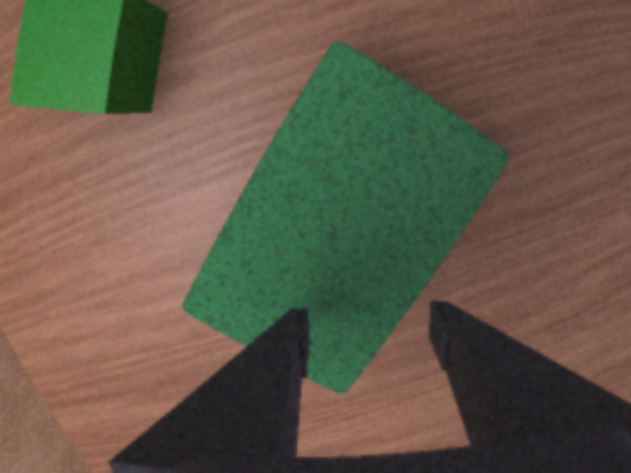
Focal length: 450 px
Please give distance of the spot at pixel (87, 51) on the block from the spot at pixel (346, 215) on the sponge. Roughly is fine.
approximately 11cm
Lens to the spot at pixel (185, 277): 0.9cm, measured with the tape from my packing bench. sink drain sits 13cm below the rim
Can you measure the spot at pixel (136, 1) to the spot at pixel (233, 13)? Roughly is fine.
approximately 5cm
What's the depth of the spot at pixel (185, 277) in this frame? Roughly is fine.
About 20cm, going by the photo. Is 0.9cm a typo?
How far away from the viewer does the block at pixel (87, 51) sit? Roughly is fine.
approximately 14cm
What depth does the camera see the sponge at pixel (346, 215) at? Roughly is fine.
approximately 15cm
